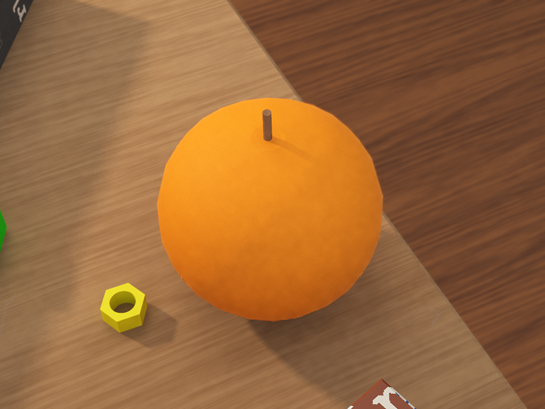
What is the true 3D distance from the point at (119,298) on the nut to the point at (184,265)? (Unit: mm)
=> 42 millimetres
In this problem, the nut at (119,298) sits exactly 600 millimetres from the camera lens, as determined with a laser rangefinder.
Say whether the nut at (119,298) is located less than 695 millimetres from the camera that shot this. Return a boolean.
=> true
